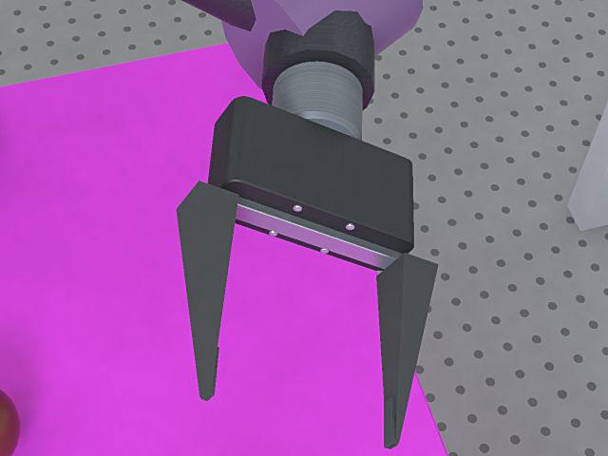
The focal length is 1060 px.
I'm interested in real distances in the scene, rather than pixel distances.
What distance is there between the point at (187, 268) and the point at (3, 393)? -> 245 millimeters.
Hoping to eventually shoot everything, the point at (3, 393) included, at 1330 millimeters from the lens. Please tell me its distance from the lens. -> 729 millimeters.
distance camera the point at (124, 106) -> 939 millimeters.
